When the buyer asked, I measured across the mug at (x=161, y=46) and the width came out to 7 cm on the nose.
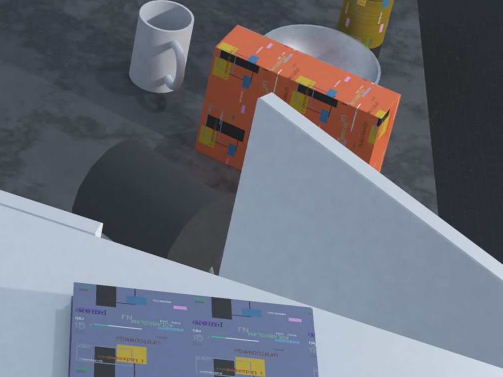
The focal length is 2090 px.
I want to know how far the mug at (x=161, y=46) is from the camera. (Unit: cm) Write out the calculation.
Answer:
Physical span ~ 7.0 cm (your figure)
Edges: (134, 41), (187, 51)
Apparent span = sqrt((187 - 134)**2 + (51 - 41)**2) = 54 px
Depth = focal length * physical span / apparent span = 2090 * 7.0 / 54 = 270.9 cm
